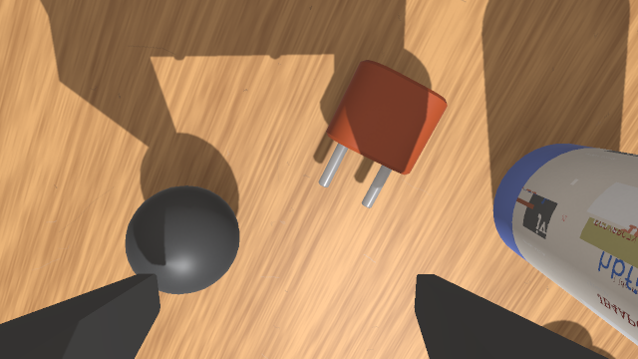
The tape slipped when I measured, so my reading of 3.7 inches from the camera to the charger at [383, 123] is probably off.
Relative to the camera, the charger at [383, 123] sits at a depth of 4.7 inches.
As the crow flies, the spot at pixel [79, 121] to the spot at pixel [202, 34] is 2.4 inches.
